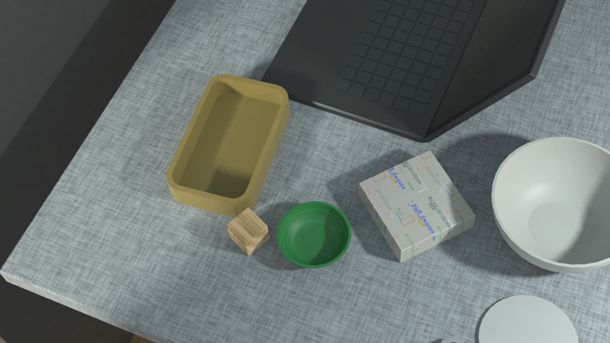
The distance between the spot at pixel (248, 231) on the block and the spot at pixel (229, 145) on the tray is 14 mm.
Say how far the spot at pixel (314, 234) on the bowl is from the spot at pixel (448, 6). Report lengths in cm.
35.7 centimetres
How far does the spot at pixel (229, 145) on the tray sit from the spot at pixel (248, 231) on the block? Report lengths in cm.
14 mm can't be right. It looks like about 13.5 centimetres.
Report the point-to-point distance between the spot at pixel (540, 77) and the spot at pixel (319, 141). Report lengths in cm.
27.9 centimetres
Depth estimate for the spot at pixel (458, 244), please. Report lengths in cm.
95 centimetres
